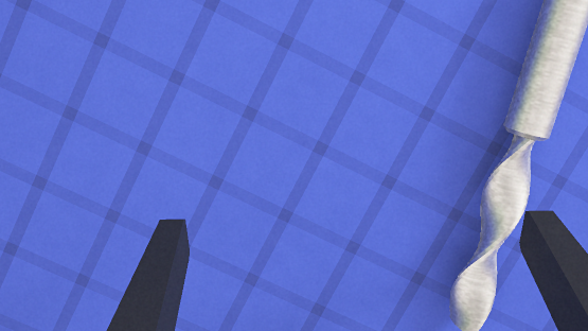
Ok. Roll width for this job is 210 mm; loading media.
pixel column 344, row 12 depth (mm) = 166
